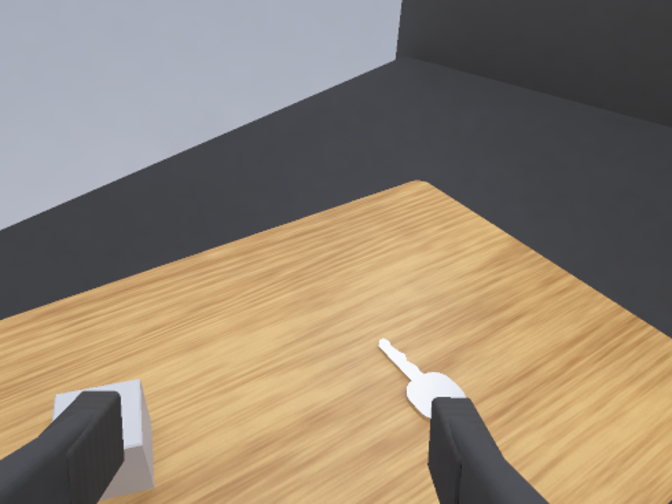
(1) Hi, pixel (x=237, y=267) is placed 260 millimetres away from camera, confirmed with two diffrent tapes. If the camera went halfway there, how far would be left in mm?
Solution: 130 millimetres
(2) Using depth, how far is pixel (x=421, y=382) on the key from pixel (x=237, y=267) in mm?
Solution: 103 millimetres
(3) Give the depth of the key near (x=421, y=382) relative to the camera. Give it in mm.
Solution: 207 millimetres
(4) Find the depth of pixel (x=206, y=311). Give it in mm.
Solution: 235 millimetres
